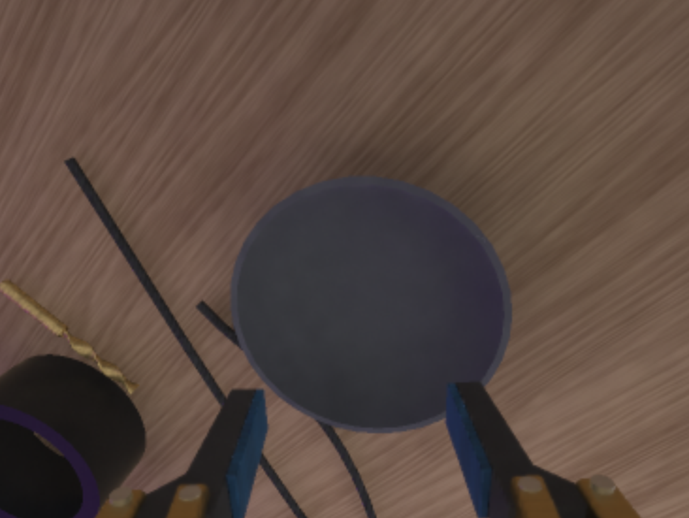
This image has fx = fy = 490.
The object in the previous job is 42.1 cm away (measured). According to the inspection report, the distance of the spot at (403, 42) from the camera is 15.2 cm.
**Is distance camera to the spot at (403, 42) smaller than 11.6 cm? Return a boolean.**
false

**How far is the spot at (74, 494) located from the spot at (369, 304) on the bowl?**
17 cm

